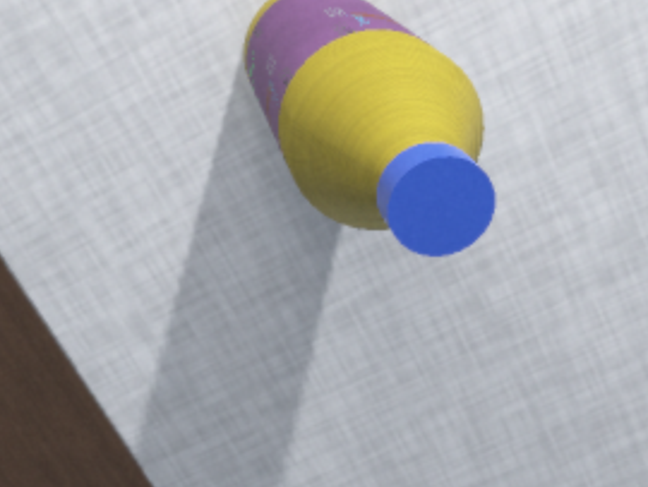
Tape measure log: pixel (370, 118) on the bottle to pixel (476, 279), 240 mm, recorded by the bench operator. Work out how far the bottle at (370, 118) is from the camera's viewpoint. 277 mm
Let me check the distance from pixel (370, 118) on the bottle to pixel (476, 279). 240 mm
